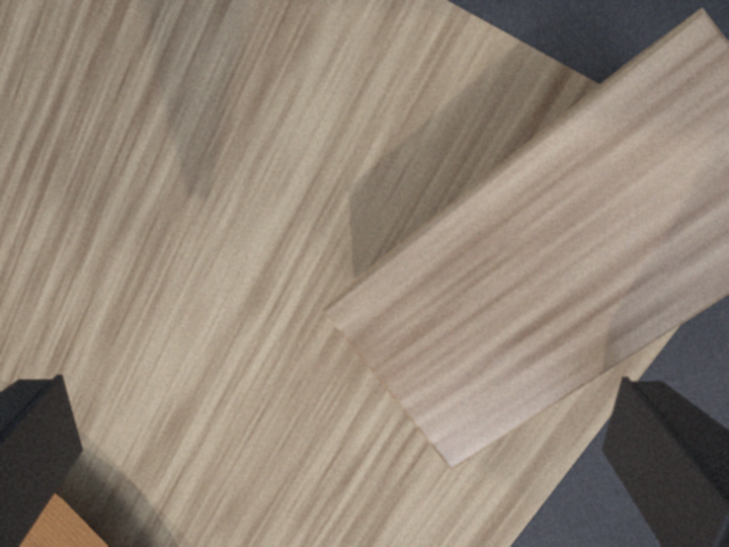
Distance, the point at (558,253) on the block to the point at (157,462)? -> 142 millimeters
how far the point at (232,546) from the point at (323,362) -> 73 millimeters
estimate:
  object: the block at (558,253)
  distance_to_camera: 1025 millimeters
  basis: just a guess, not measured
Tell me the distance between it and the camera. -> 97 millimeters
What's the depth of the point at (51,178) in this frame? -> 155 millimeters
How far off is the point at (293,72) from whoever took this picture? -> 137 millimeters
